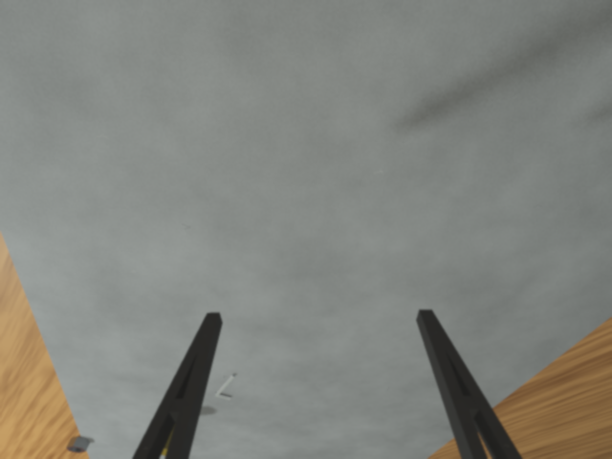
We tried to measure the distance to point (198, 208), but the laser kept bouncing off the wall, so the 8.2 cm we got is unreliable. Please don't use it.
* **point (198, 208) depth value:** 15.8 cm
